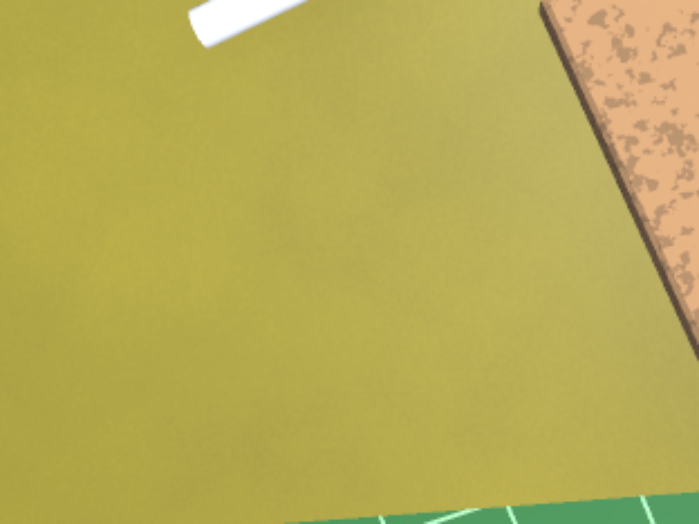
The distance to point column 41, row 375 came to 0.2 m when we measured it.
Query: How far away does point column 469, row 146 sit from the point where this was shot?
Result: That's 0.182 m.
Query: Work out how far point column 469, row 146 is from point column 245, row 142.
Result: 0.038 m
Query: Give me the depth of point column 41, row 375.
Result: The depth is 0.2 m.
